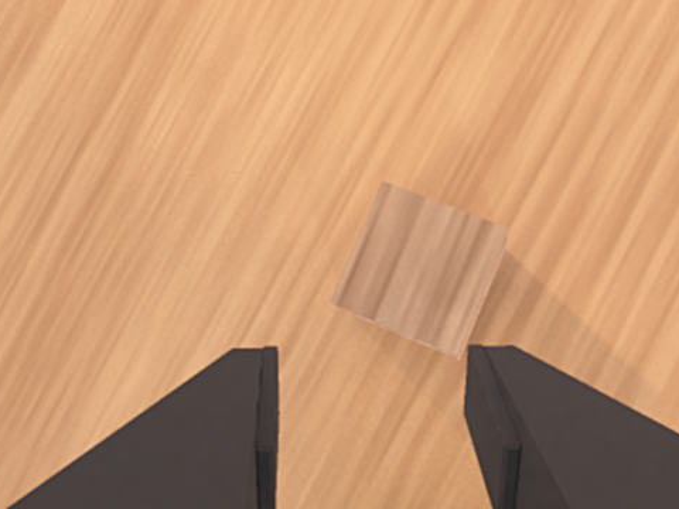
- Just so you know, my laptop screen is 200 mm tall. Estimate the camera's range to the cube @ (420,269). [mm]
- 152 mm
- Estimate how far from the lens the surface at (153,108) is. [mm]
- 189 mm
